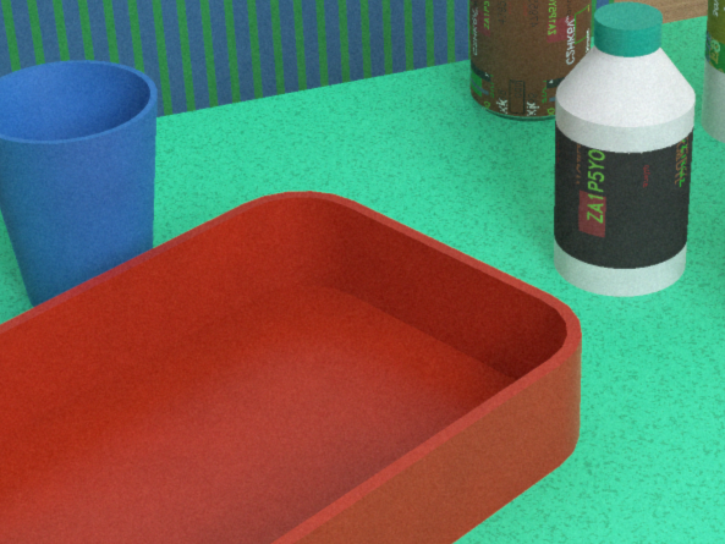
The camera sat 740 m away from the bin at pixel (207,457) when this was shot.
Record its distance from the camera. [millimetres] About 741 mm, going by the photo. Is 740 m a typo?
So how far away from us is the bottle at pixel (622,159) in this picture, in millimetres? Approximately 795 mm
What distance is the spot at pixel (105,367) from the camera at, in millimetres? Approximately 788 mm
